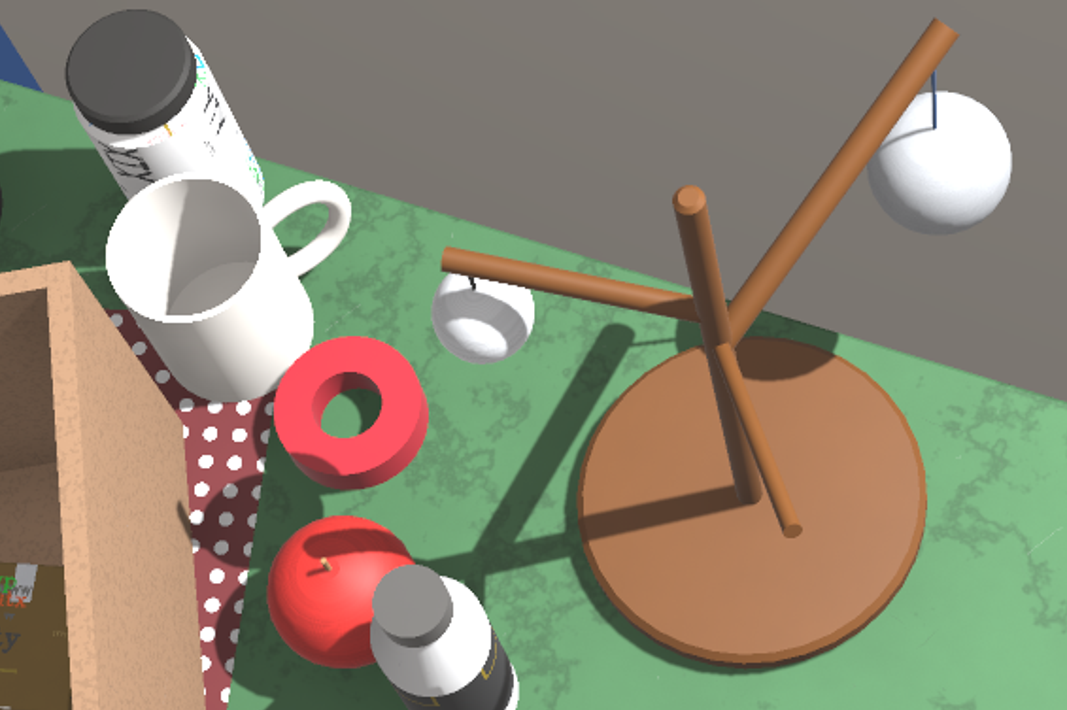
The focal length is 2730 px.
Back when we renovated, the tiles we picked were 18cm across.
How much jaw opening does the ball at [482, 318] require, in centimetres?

3.8 centimeters

